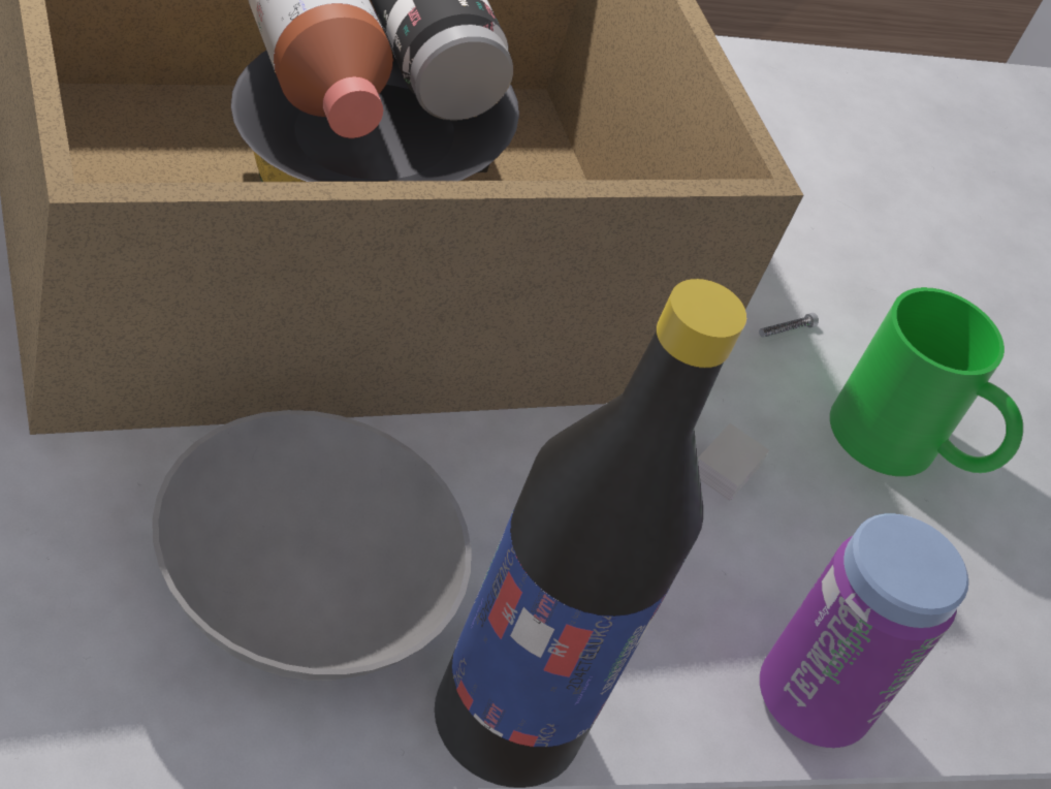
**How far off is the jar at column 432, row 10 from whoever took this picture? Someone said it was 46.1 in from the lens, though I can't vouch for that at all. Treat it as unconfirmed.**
Approx. 37.2 in

